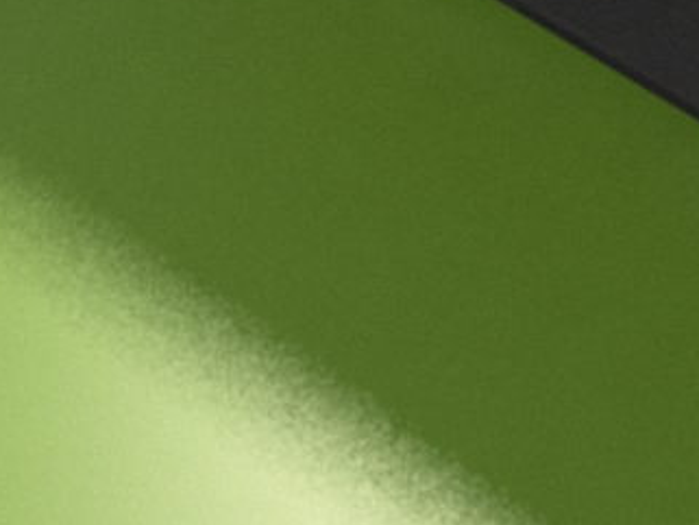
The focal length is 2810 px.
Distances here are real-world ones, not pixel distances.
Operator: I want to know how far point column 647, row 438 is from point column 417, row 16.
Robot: 220 mm.
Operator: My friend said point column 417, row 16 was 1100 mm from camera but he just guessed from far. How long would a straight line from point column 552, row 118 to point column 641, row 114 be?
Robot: 34 mm.
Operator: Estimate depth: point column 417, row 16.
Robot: 1082 mm.
